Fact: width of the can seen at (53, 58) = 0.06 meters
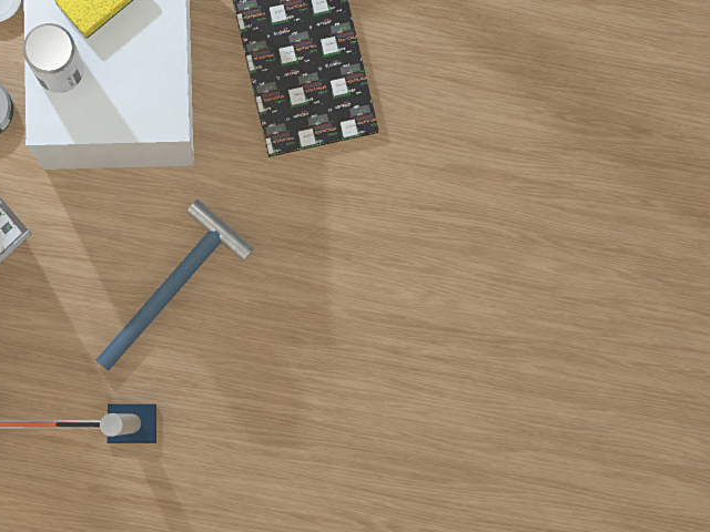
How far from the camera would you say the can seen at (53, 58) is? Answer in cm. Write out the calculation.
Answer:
Real size = 6.0 cm (given)
Opposite edges: (31, 68), (76, 46)
Size in the image = √((76 − 31)² + (68 − 46)²) = 50 px
Focal length ≈ 1540 px
Distance = focal length × real size / size in the image = 1540 × 6.0 / 50 = 184.8 cm
